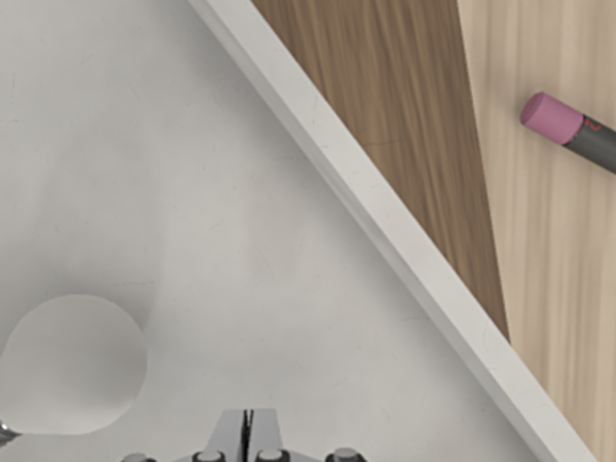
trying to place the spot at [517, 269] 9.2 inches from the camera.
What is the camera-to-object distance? 7.4 inches
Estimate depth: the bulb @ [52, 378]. 5.7 inches
